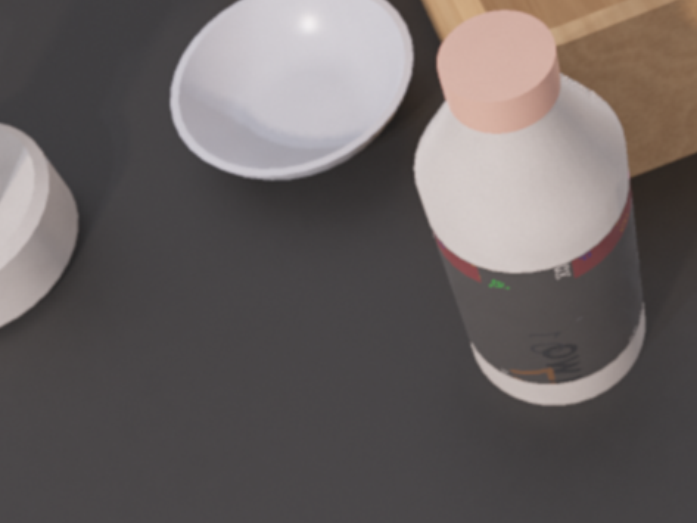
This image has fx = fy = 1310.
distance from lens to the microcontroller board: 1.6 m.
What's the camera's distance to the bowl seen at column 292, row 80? 0.529 m.
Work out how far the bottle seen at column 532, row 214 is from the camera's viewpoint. 0.345 m.
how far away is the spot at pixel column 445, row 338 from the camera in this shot 0.454 m.
